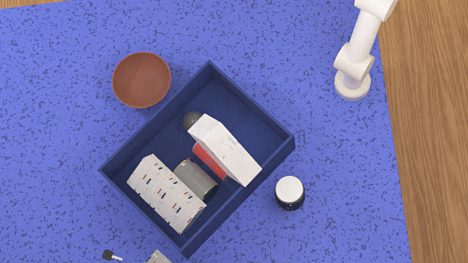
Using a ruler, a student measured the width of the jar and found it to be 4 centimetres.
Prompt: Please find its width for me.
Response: 4 centimetres

